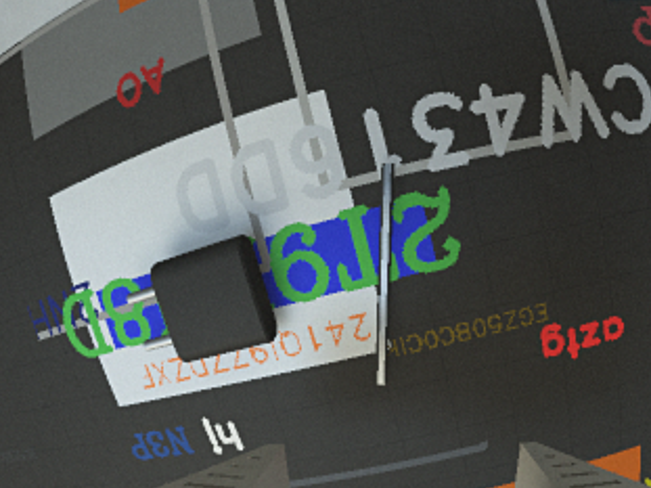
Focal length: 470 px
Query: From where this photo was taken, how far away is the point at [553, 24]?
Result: around 14.3 cm
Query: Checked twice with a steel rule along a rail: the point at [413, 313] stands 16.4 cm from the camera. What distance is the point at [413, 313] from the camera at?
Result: 16.4 cm
